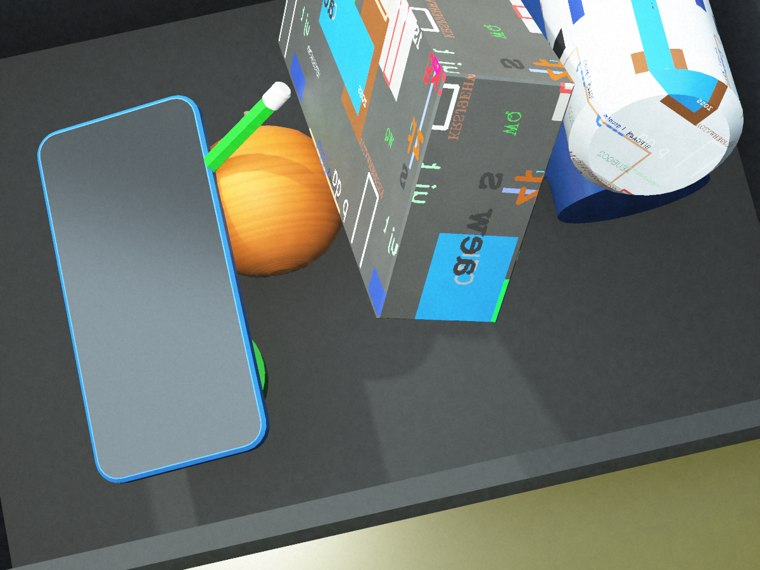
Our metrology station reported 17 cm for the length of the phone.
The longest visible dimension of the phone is 17 cm.
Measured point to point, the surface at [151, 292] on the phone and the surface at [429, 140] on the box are 22.8 cm apart.
